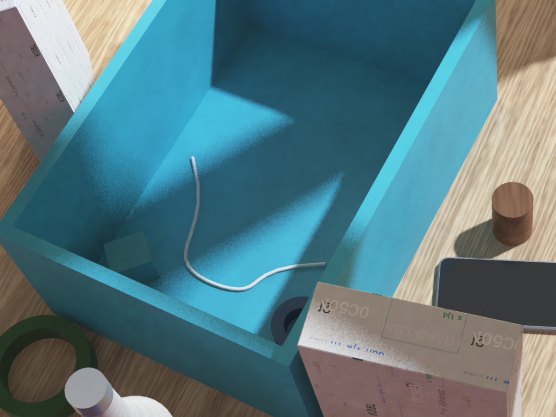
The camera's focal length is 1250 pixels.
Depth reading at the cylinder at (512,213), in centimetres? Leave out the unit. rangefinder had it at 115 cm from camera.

115

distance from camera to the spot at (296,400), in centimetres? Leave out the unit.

106

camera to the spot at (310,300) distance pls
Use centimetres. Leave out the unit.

101

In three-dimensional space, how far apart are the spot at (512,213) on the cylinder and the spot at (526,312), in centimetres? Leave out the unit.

9

